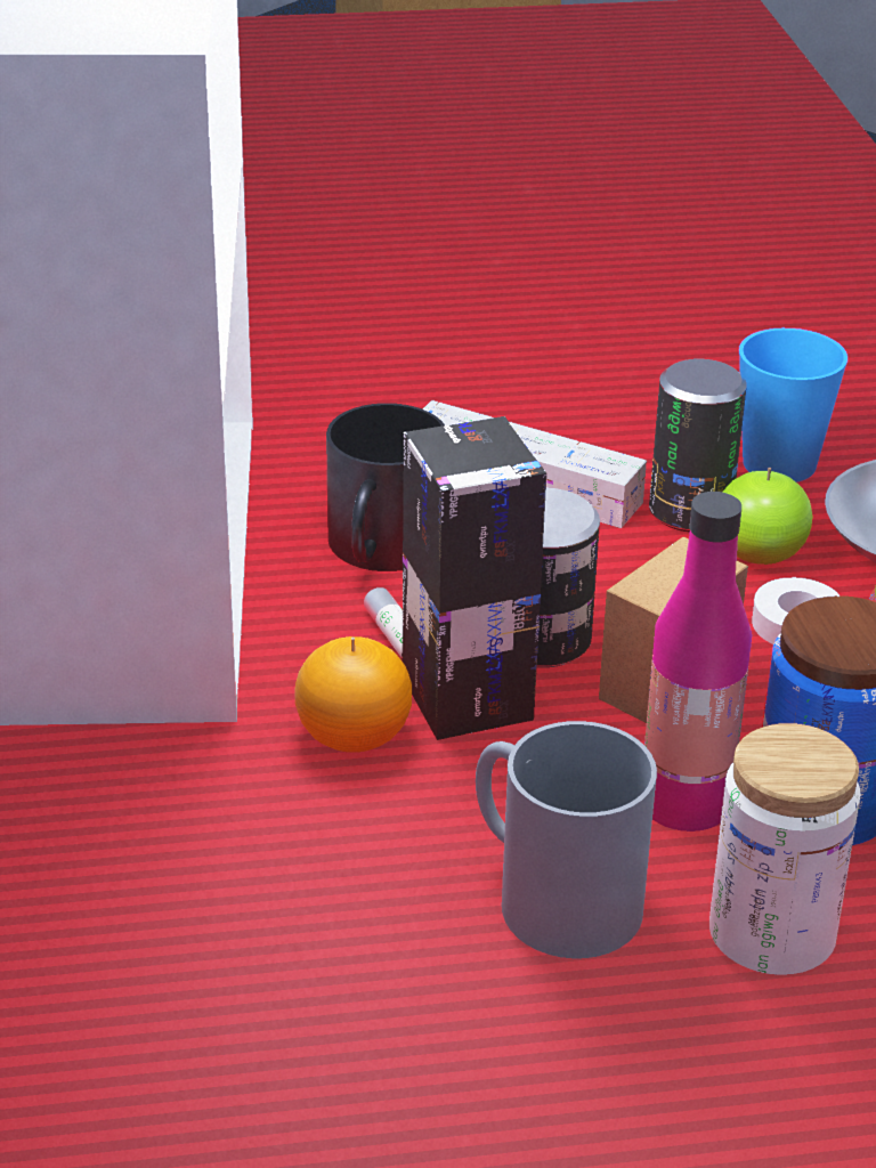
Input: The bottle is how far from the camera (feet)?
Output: ~4.3 feet.
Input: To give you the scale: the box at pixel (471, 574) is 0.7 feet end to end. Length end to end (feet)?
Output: 0.7 feet.
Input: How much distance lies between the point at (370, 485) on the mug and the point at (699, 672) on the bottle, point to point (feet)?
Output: ~1.2 feet.
